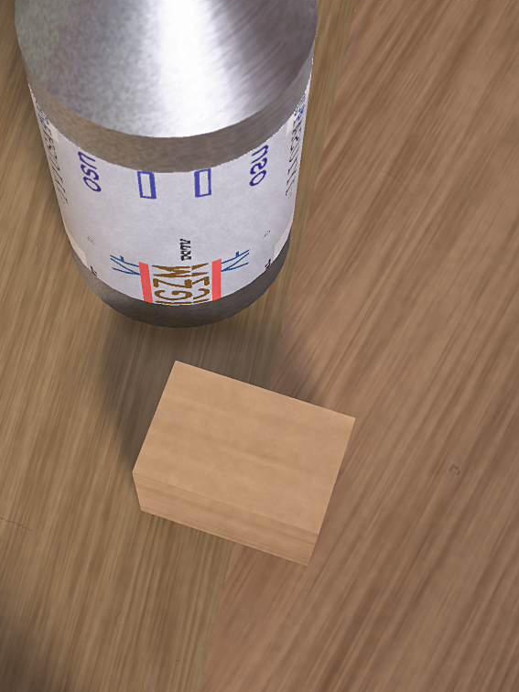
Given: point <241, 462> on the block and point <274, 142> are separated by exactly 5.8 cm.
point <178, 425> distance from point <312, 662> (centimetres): 5.5
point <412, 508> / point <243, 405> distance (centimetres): 4.7
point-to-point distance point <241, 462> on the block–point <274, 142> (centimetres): 5.8
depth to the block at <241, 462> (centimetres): 20.9
